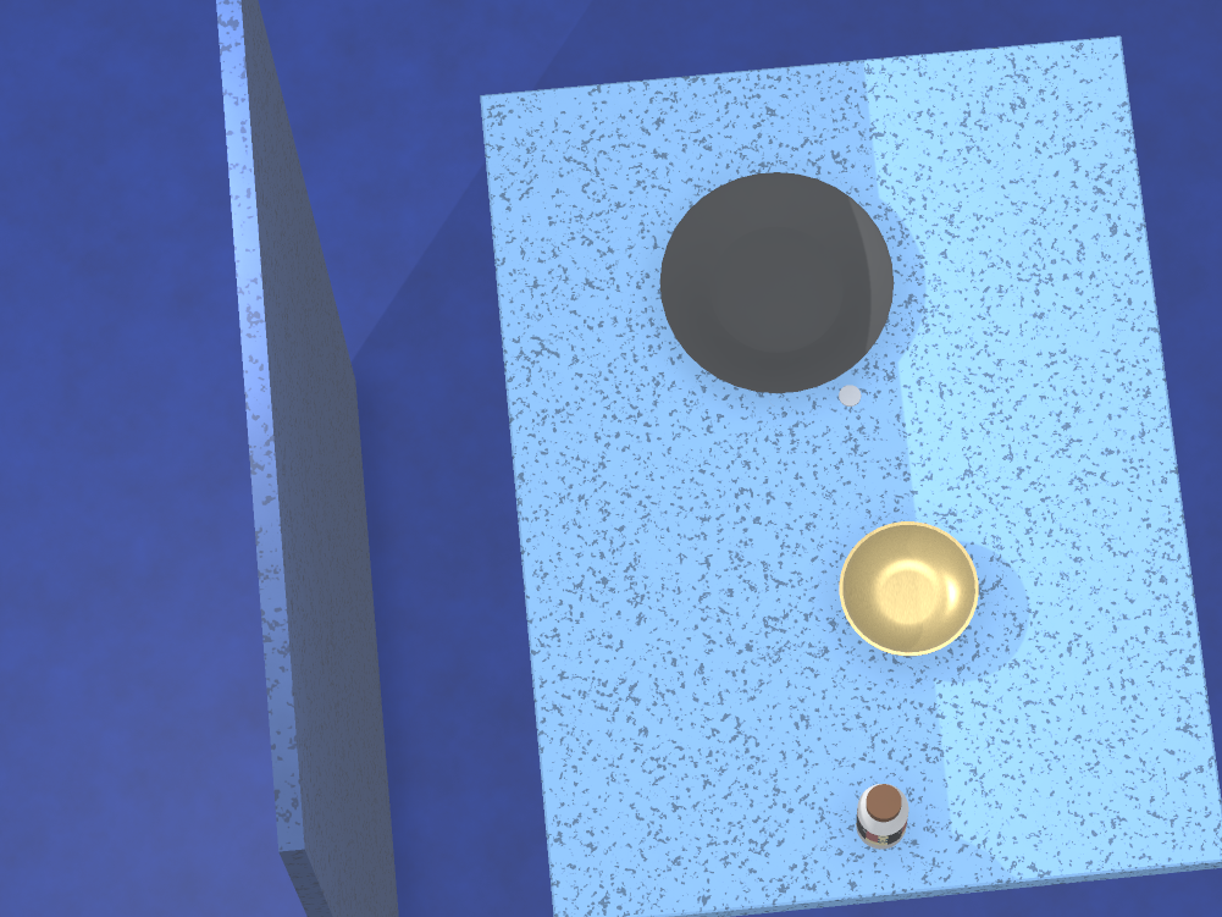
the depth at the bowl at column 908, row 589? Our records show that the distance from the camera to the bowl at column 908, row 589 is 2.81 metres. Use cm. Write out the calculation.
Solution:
Distance ~ 281.0 cm (your figure)
Answer: 281.0 cm
